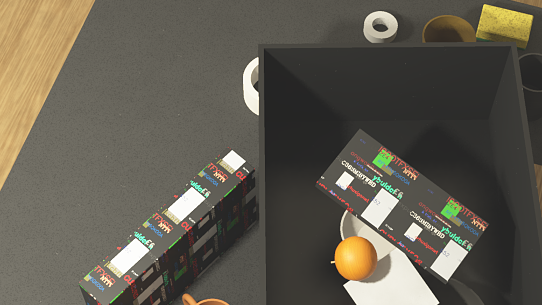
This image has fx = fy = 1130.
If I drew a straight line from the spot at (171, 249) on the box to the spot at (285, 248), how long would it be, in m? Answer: 0.25
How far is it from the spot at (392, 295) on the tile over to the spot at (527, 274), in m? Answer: 0.2
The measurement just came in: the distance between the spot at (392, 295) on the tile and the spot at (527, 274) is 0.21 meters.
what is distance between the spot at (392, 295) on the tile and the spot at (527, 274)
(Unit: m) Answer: 0.21
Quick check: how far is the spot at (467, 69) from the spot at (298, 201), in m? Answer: 0.36
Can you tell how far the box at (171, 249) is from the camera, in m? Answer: 1.7
